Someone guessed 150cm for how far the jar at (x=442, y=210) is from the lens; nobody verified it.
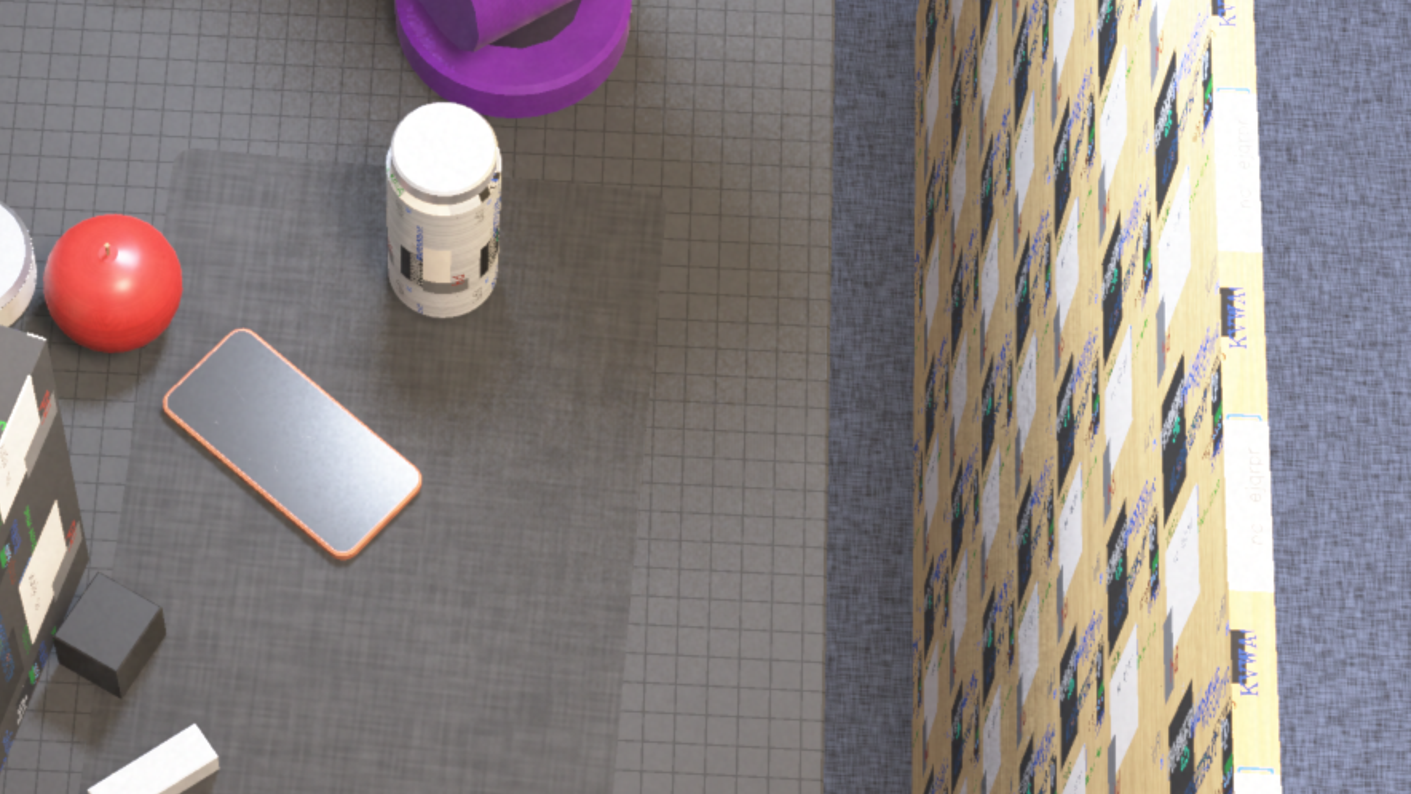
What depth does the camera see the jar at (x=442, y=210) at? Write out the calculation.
Physical size ~ 6.1 cm
Endpoints: (388, 210), (498, 210)
Size in pixels = 498 - 388 = 110 px
Focal length ~ 3940 px
Depth = focal length * physical size / size in pixels = 3940 * 6.1 / 110 = 218.5 cm
